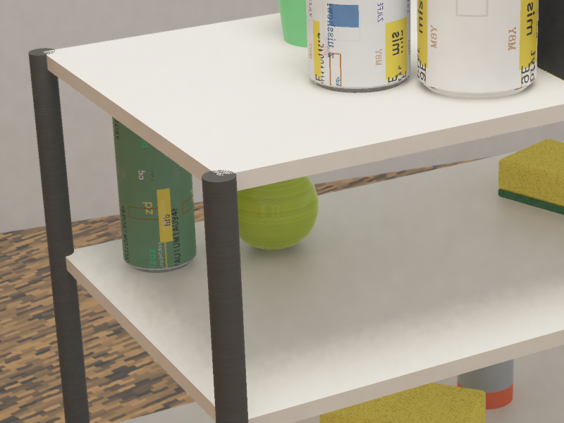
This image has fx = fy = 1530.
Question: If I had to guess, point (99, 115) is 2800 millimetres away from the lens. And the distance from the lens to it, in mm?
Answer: 4742

